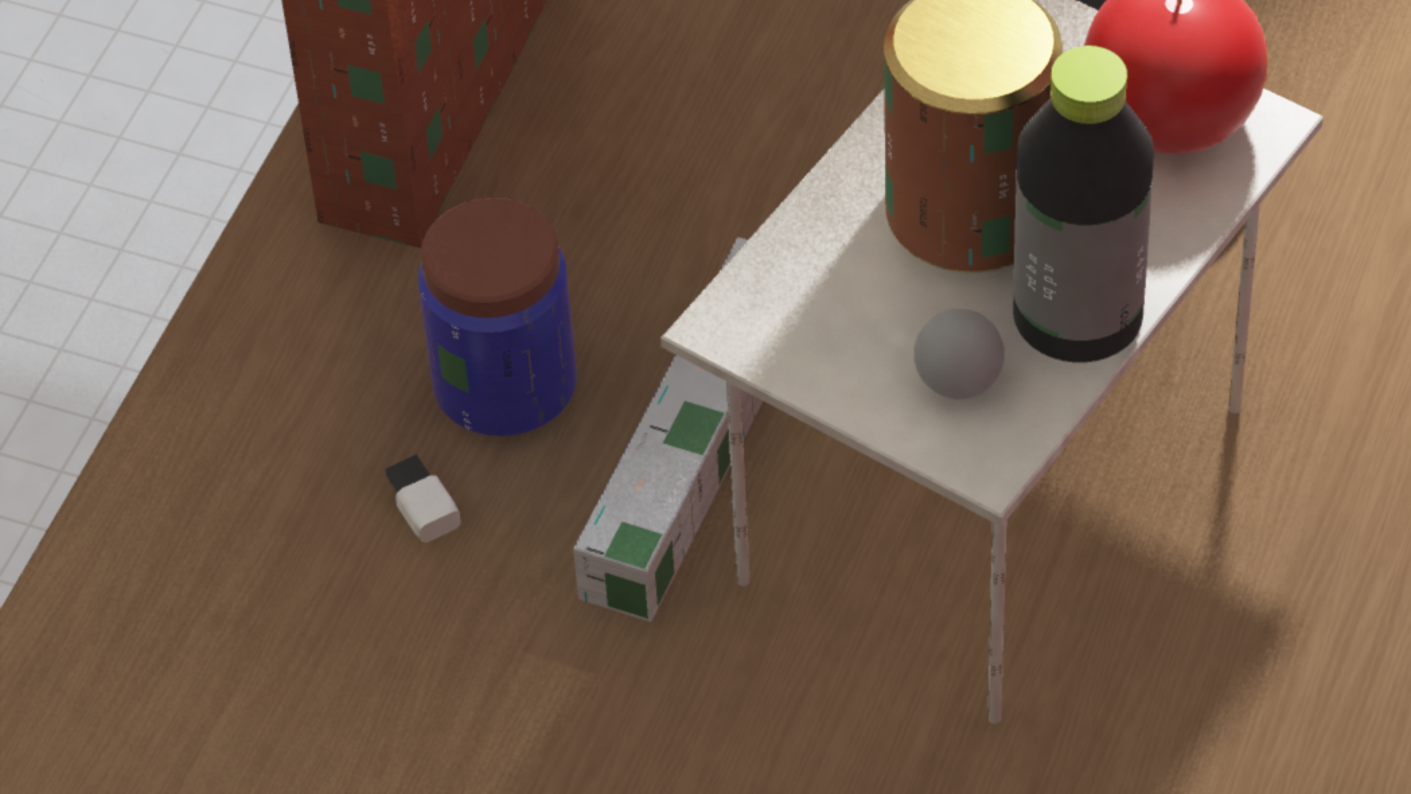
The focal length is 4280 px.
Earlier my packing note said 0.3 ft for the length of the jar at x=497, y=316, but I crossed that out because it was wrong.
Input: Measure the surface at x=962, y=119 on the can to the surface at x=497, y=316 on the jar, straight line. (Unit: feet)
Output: 1
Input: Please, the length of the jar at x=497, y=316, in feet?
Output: 0.4
